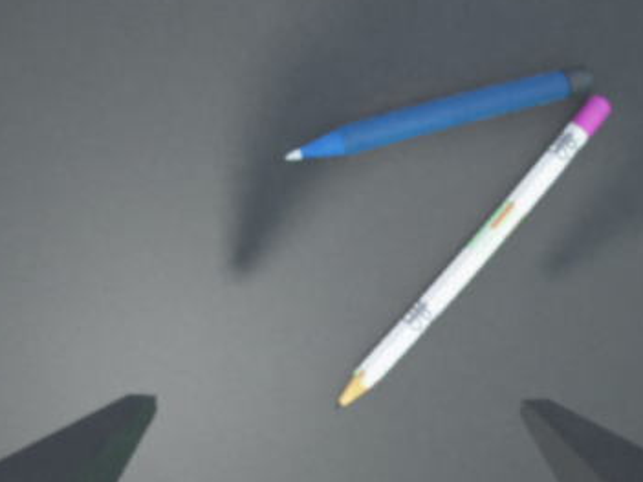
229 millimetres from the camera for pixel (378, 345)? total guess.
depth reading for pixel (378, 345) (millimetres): 188
